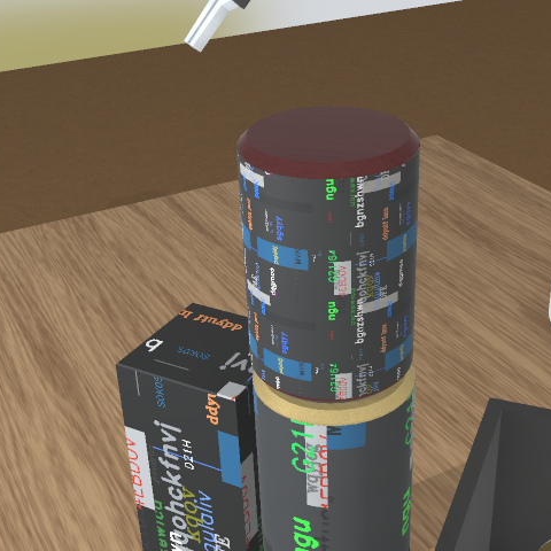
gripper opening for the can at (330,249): 7.1 cm
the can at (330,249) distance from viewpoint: 36.2 cm
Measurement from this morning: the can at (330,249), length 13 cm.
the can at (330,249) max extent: 13 cm
